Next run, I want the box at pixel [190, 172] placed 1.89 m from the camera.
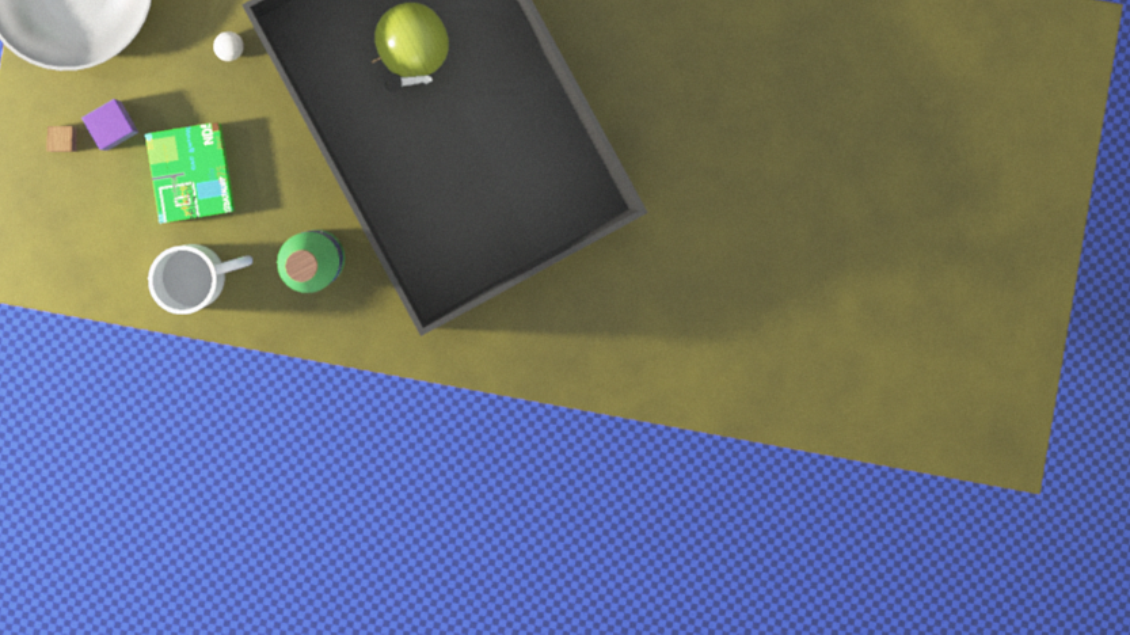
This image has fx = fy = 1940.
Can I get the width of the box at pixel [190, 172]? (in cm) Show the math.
Distance from the camera ≈ 204.7 cm
Opposite edges: (154, 178), (227, 166)
Size in the image = √((227 - 154)² + (178 - 166)²) = 74 px
Actual size = distance from the camera · size in the image / focal length = 204.7 · 74 / 1940 = 7.8 cm
